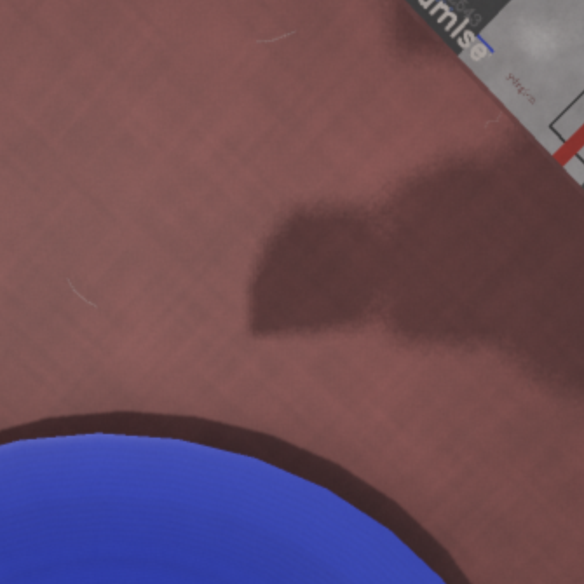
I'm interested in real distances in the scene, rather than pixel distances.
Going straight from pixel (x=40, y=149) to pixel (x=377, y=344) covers 10.9 cm.
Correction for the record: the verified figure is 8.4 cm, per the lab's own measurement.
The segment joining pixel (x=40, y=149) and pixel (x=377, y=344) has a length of 8.4 cm.
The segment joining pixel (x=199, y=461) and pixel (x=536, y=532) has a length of 8.2 cm.
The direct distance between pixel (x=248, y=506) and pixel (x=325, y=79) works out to 9.2 cm.
